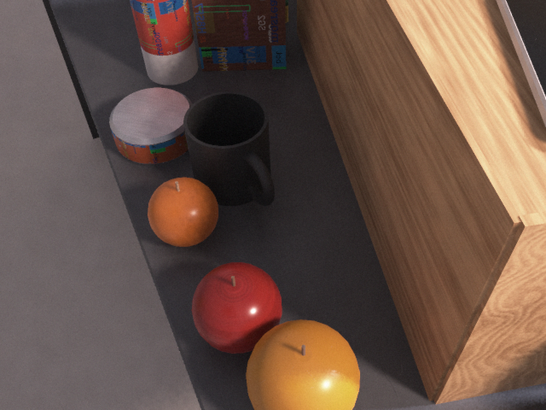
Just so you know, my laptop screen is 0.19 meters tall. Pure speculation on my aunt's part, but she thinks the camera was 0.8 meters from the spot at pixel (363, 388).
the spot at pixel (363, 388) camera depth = 0.421 meters
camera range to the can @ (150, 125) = 0.559 meters
